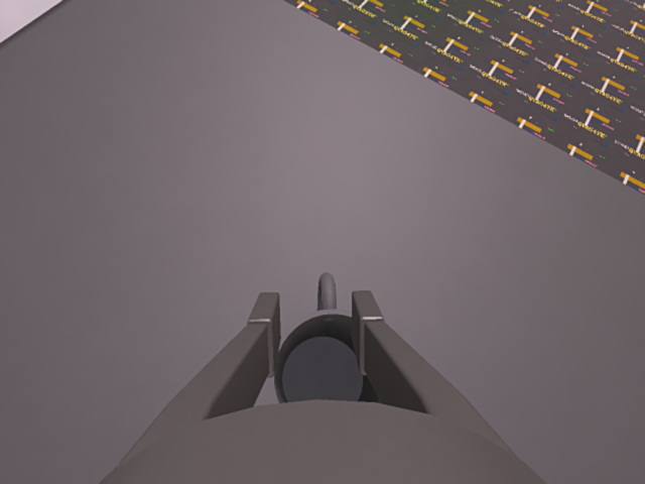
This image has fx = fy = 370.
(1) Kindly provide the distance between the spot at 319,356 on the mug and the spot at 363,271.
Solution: ~9 centimeters.
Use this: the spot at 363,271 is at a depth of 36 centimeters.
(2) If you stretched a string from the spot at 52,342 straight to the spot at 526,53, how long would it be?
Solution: ~194 centimeters.
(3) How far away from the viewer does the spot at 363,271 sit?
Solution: 36 centimeters.
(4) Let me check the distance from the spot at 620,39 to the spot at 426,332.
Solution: ~209.4 centimeters.
